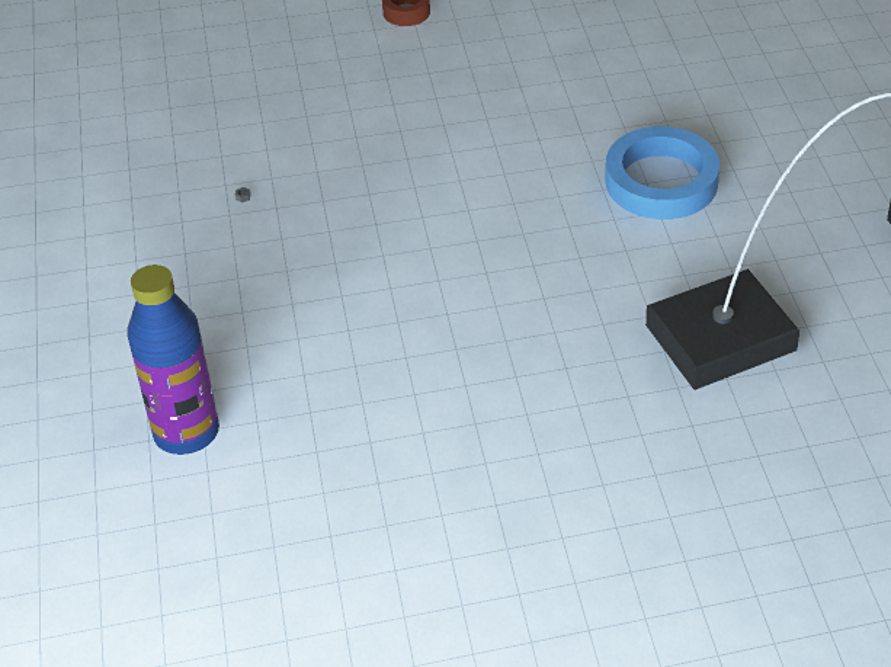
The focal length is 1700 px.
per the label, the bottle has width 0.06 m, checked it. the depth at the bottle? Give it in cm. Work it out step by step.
Actual size = 6.0 cm (as stated)
Endpoints: (135, 367), (203, 351)
Size in the image = √((203 - 135)² + (367 - 351)²) = 70 px
Distance = focal length × actual size / size in the image = 1700 × 6.0 / 70 = 145.7 cm
